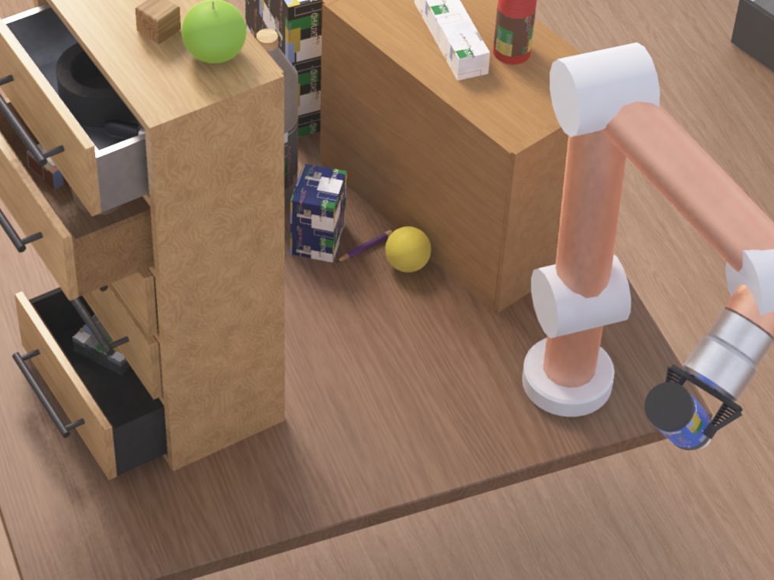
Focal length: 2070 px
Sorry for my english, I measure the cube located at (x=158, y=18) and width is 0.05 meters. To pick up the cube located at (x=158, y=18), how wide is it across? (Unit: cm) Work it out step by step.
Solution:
Real size = 5.0 cm (from the question)
Answer: 5.0 cm
